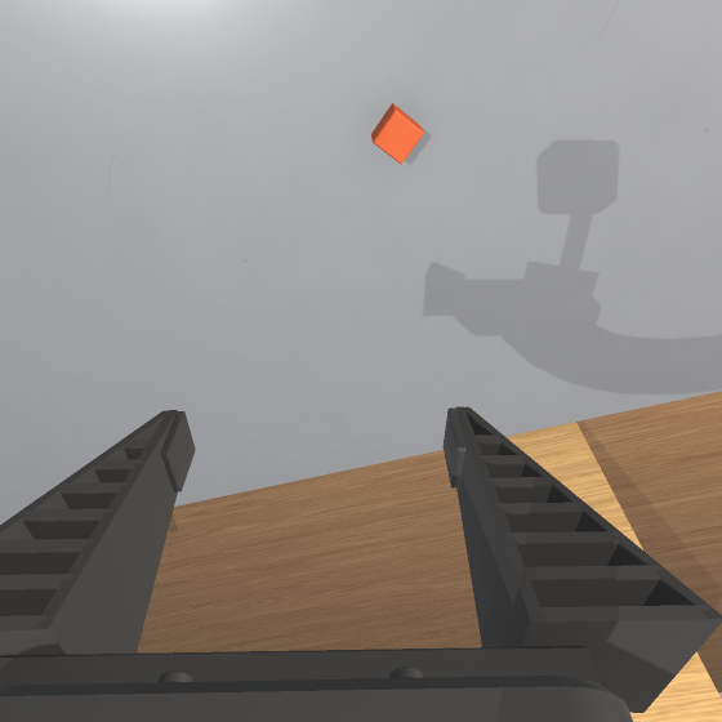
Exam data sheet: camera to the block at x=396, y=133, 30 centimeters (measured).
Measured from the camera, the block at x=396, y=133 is 30 centimeters away.
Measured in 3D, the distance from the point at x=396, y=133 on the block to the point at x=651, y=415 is 160.2 centimeters.
